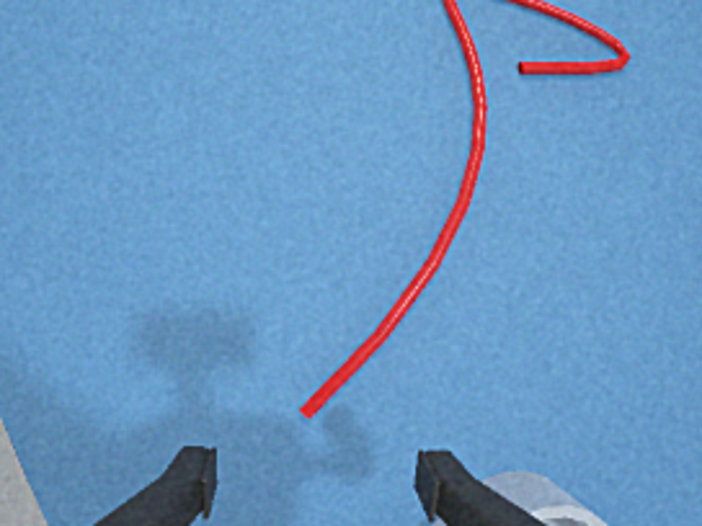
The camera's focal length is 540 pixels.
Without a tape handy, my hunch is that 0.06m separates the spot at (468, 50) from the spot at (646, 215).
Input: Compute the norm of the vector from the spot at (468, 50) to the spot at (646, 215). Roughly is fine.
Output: About 0.12m
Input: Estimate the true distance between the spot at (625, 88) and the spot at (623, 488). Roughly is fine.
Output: About 0.21m
